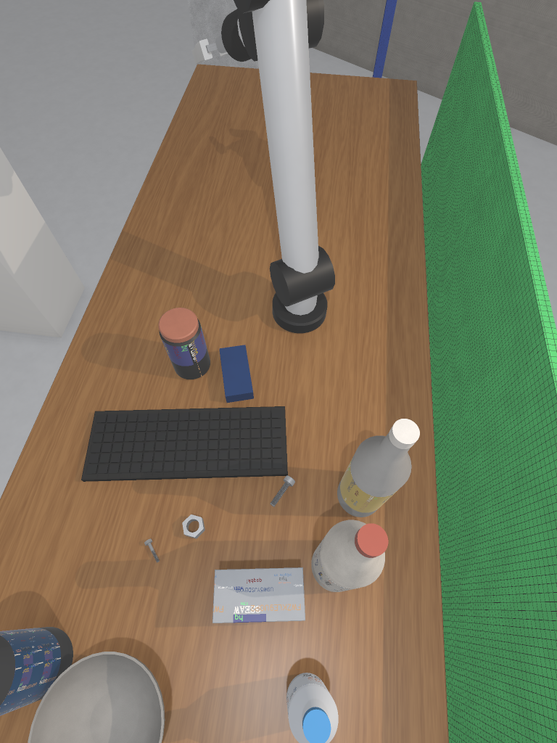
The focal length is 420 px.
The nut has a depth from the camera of 68 cm.
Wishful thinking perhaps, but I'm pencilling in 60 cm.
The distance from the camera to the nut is 68 cm.
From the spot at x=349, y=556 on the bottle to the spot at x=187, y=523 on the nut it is 33 cm.
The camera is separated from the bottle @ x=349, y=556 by 46 cm.
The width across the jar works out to 7 cm.
